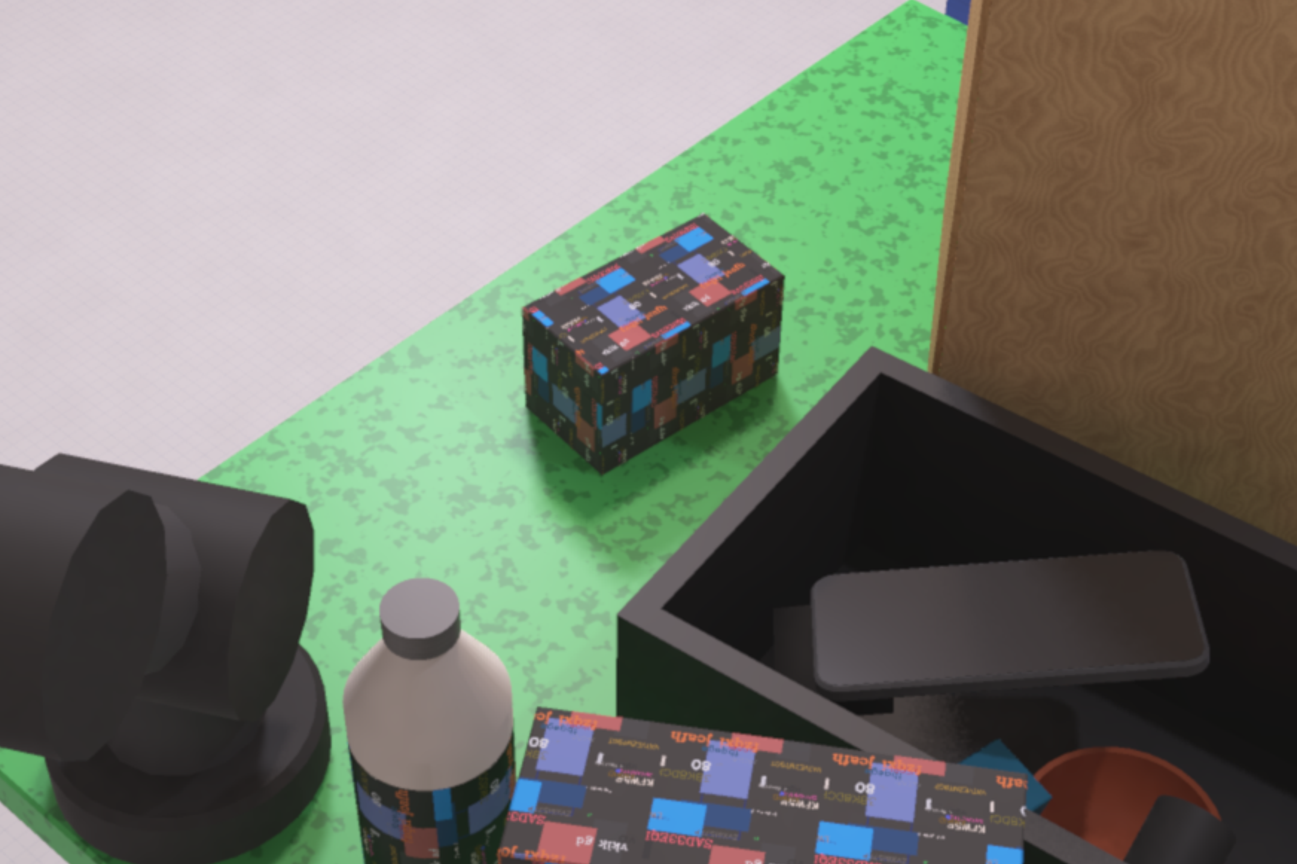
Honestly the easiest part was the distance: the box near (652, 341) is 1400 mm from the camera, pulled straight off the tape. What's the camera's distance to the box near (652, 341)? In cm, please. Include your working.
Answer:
Depth: about 140.0 cm (from the question)
There's nothing to calculate: the depth is 140.0 cm.
